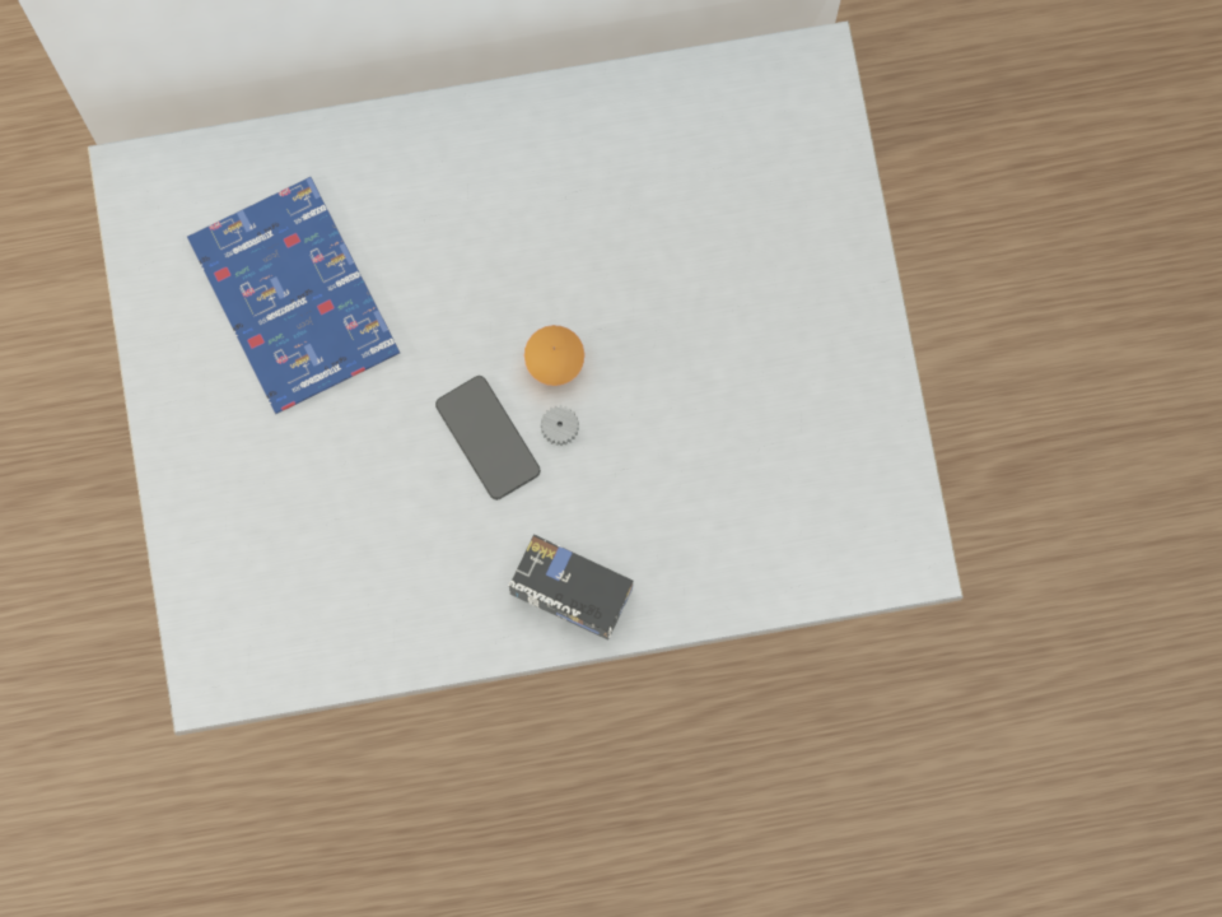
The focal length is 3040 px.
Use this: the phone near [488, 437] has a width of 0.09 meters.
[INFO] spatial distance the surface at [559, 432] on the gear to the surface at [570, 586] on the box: 0.27 meters
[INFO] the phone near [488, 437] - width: 0.09 meters
